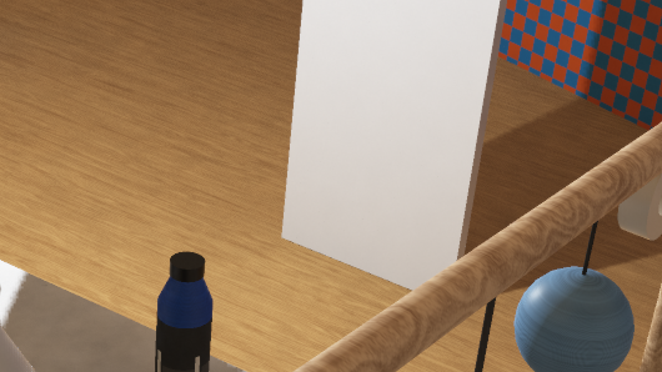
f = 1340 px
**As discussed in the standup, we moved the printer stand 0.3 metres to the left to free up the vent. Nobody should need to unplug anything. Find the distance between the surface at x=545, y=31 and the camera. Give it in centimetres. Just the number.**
385.3

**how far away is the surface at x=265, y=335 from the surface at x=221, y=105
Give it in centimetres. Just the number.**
106

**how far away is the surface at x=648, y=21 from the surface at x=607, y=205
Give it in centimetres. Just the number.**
300.3

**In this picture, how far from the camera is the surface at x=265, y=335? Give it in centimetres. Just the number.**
257

